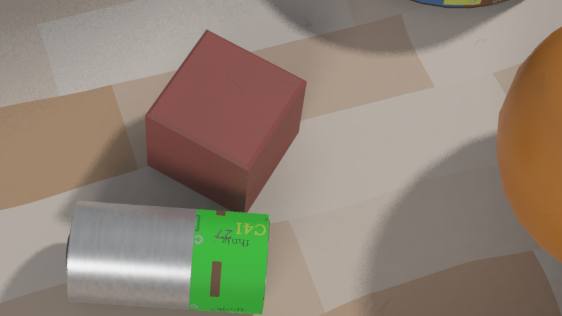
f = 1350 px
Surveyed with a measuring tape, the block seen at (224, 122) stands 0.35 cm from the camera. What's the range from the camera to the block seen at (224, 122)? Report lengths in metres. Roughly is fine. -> I think there's been a mix-up: it looks like 0.35 meters, not 0.35 cm.
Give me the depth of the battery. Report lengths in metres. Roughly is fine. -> 0.34 meters.
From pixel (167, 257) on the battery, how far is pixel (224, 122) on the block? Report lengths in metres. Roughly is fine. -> 0.04 meters.
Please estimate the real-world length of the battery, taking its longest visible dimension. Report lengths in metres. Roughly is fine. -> 0.05 meters.
